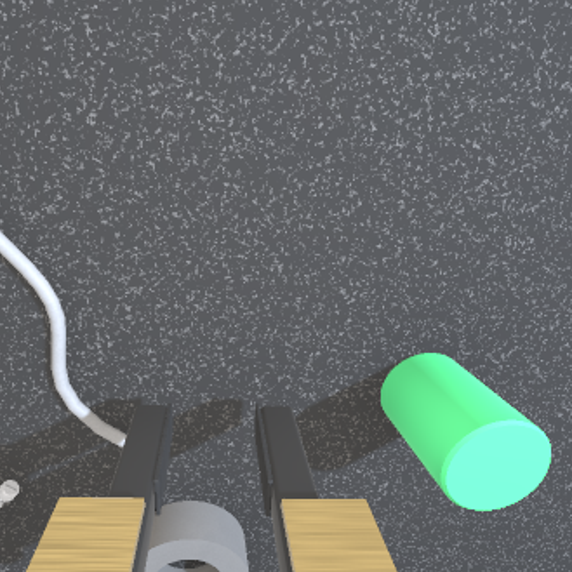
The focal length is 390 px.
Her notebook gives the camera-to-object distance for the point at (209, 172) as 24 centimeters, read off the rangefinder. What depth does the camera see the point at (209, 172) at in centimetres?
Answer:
24 centimeters
